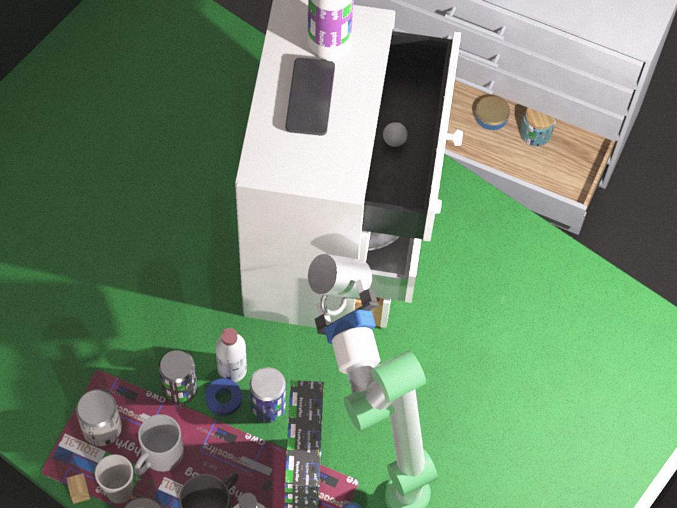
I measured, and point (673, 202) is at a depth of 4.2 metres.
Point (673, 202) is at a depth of 4.2 metres.
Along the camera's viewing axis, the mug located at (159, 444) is 3.1 metres out.
